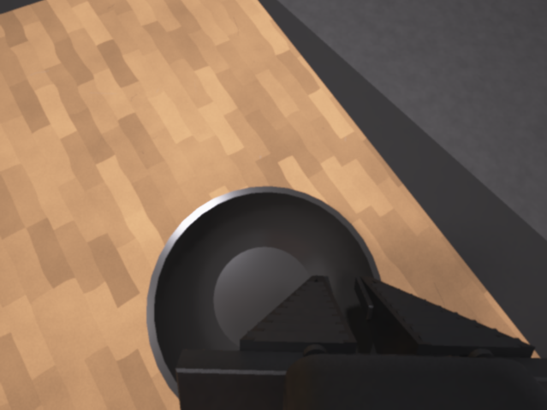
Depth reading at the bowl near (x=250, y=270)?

Roughly 15.9 cm.

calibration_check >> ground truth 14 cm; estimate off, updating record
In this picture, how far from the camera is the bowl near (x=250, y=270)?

14 cm.

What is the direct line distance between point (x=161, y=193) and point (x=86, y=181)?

Roughly 3.7 cm.

